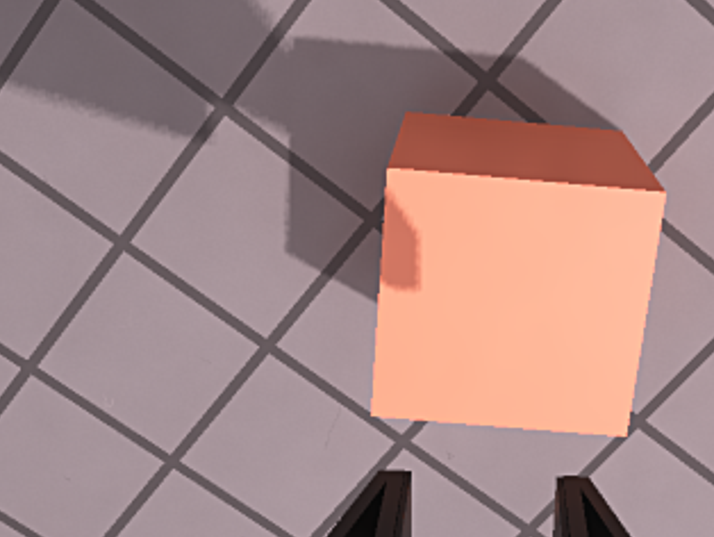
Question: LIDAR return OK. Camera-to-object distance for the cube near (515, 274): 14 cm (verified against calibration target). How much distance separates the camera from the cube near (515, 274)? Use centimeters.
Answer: 14

